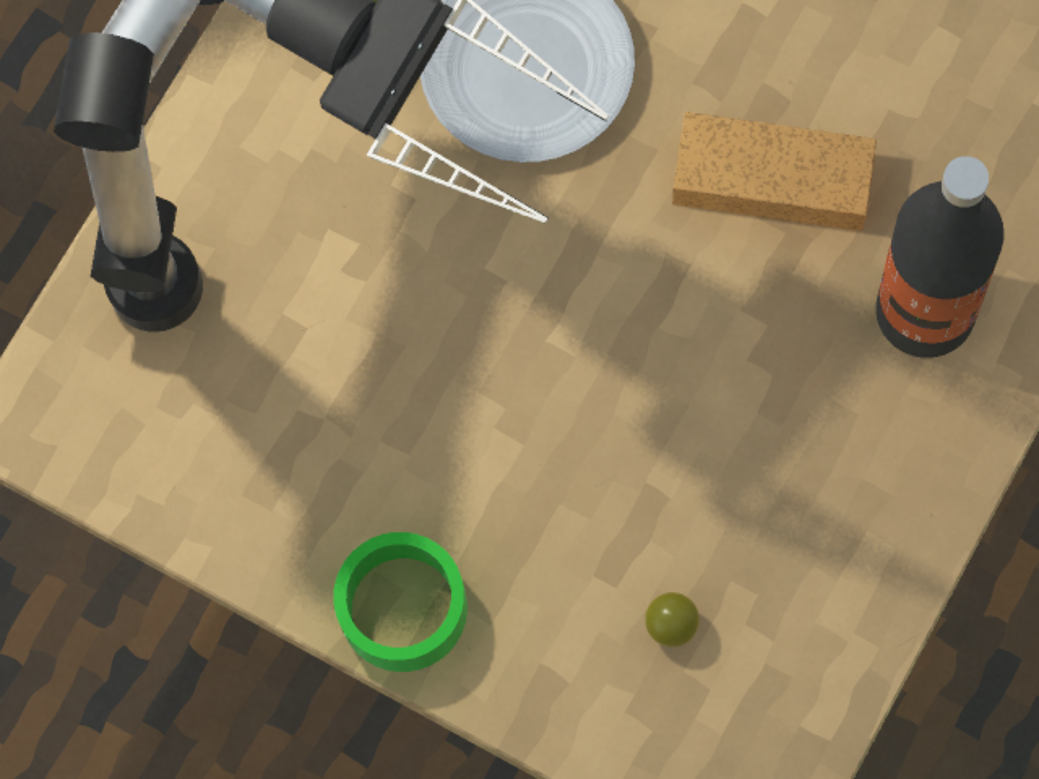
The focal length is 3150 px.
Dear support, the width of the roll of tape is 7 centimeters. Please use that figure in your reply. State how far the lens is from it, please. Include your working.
Physical span ≈ 7.0 cm (given)
Edge pixels: (342, 630), (458, 572)
Span in the image = sqrt((458 - 342)^2 + (630 - 572)^2) = 130 px
Depth = focal length * physical span / span in the image = 3150 * 7.0 / 130 = 169.6 cm
